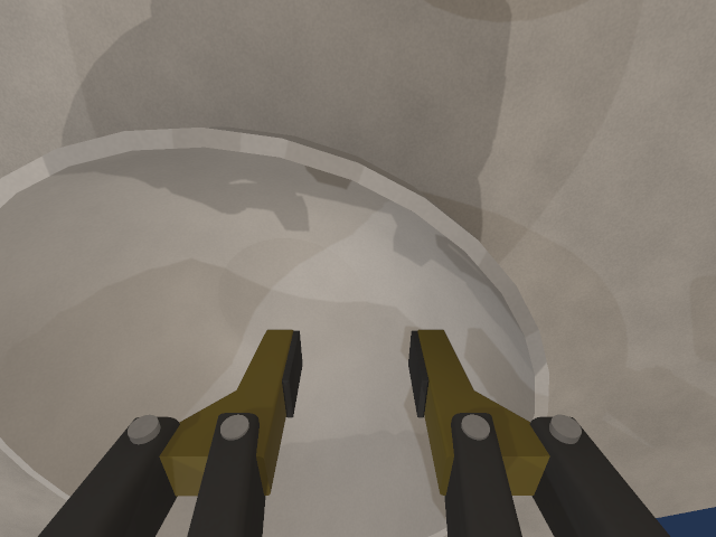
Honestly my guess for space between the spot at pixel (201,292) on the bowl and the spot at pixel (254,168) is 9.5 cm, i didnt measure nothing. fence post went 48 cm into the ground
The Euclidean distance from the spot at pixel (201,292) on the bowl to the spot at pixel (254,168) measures 6.3 cm.
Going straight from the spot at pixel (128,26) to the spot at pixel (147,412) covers 12.5 cm.
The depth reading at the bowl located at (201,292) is 13.6 cm.
